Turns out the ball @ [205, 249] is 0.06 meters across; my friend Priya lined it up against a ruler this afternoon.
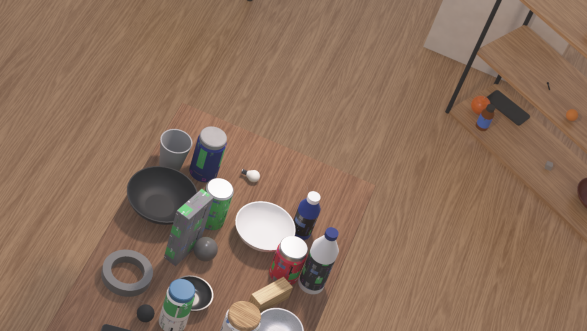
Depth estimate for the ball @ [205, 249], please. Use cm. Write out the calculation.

Actual size = 6.0 cm (as stated)
Edges: (194, 254), (216, 243)
Apparent size = sqrt((216 - 194)^2 + (254 - 243)^2) = 25 px
Focal length: about 1400 px
Distance from the camera = focal length * actual size / apparent size = 1400 * 6.0 / 25 = 336.0 cm
